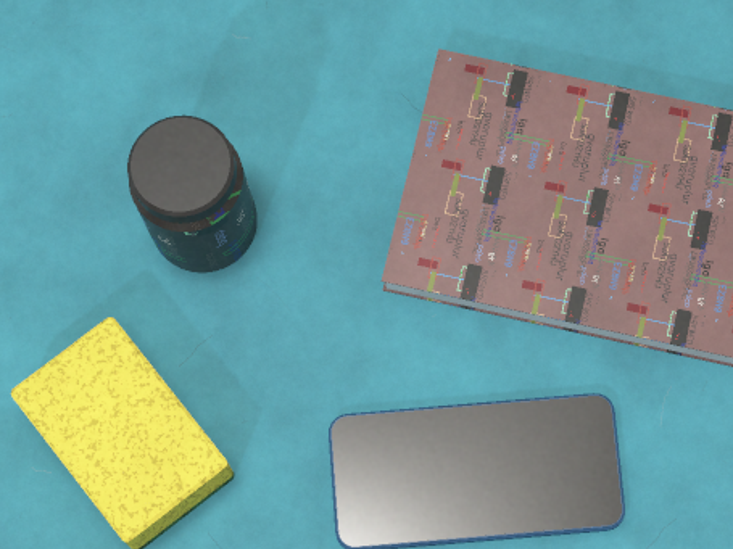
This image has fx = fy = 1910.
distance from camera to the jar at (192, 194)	100.5 cm
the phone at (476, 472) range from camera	104.7 cm
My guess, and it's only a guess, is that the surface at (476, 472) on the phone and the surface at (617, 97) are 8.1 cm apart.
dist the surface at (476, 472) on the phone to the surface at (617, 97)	23.2 cm
